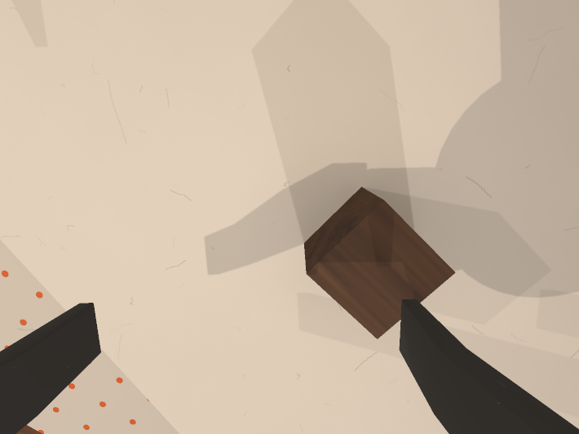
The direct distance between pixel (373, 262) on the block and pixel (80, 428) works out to 181 millimeters.
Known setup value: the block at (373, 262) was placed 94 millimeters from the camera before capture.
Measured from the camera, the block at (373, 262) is 94 millimeters away.
